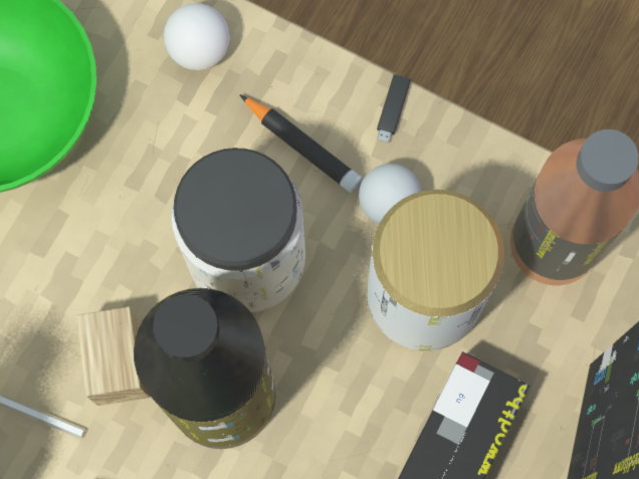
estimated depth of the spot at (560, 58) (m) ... 1.81
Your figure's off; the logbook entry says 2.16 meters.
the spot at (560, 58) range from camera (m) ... 2.16
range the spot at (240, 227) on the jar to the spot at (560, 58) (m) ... 1.41
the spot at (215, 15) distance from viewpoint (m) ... 1
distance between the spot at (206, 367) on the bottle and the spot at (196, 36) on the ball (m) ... 0.33
